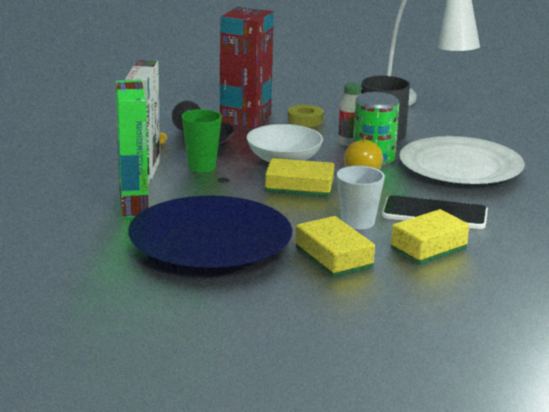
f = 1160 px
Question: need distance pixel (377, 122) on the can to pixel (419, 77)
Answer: I'd say 0.51 m.

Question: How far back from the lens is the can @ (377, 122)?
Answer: Roughly 1.94 m from the viewpoint.

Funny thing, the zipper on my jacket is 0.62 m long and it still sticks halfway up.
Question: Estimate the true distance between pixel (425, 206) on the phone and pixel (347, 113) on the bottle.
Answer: 0.3 m

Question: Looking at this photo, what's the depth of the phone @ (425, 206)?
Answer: Maybe 1.81 m.

